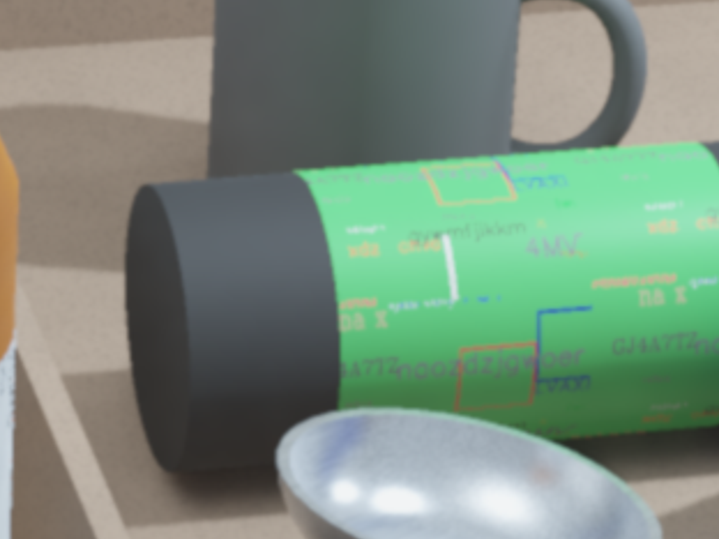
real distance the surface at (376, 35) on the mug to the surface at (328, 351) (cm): 13
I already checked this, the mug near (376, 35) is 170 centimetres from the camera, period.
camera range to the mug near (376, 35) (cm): 170
